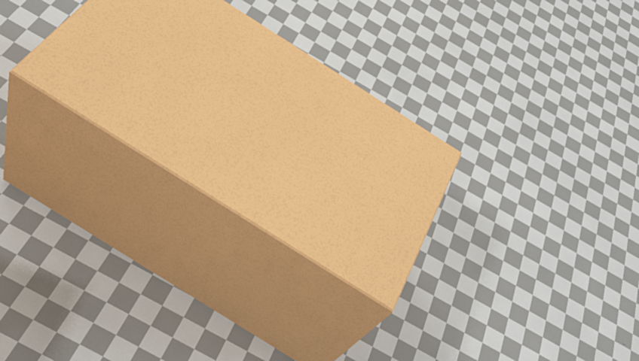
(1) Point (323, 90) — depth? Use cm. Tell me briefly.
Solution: About 36.9 cm.
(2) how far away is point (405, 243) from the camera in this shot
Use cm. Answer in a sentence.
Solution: It's about 34 cm away.
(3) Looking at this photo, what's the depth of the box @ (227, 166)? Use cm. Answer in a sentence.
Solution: The camera is 32.6 cm from the box @ (227, 166).
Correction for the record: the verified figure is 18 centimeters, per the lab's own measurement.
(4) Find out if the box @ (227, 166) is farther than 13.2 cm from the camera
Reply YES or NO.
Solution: YES
